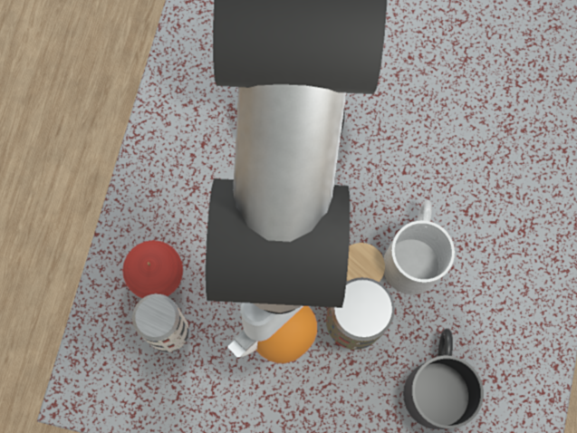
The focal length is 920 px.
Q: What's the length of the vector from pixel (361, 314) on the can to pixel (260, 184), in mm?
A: In the real scene, pixel (361, 314) on the can and pixel (260, 184) are separated by 380mm, point to point.
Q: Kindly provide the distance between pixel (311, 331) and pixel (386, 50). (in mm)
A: Between pixel (311, 331) and pixel (386, 50), the distance is 445mm.
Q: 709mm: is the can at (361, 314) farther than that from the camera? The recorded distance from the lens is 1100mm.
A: yep
